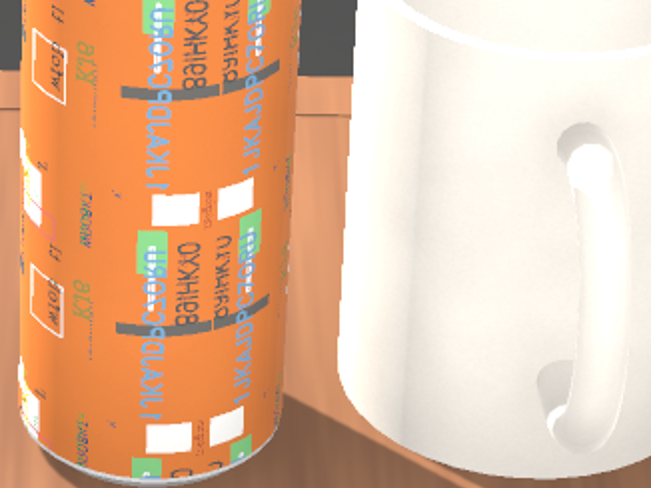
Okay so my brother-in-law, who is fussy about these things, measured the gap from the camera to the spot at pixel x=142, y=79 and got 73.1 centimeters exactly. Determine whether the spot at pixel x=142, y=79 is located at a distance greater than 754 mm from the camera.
no

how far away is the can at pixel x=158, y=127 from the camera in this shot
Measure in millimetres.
736 mm.

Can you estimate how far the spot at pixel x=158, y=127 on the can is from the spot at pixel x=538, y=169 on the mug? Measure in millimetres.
Straight line: 70 mm.

